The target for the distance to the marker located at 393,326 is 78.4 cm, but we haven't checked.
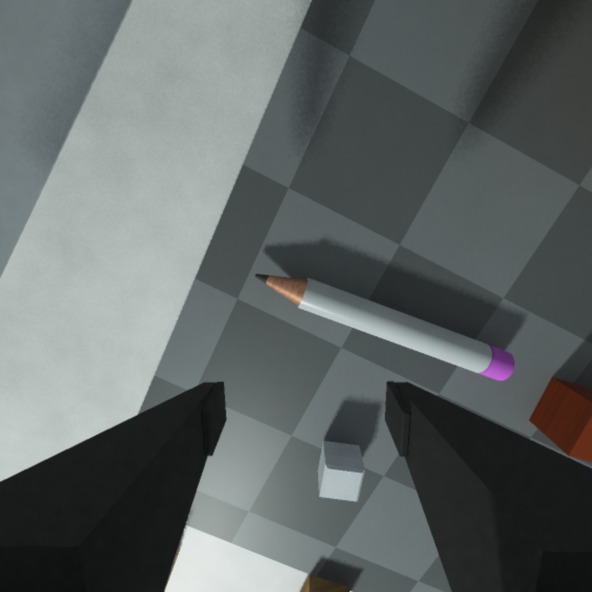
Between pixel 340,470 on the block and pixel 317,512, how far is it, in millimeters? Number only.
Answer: 49
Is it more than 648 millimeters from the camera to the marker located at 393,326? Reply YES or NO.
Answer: NO
